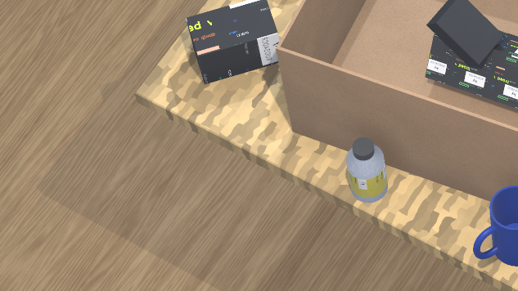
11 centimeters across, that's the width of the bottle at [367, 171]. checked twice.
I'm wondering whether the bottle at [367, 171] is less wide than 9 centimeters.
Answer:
Nope
